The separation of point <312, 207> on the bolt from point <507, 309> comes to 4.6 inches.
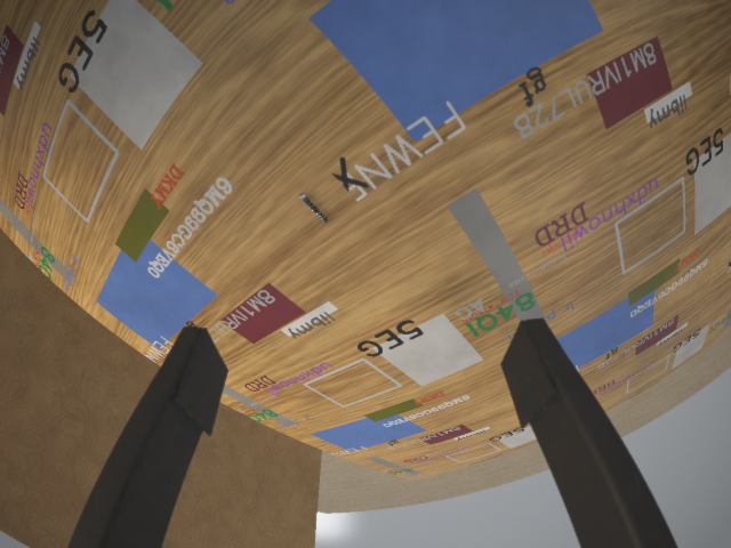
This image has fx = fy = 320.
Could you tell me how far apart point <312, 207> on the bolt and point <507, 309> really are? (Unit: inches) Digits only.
4.6
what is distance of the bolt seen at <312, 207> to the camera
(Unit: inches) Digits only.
4.9
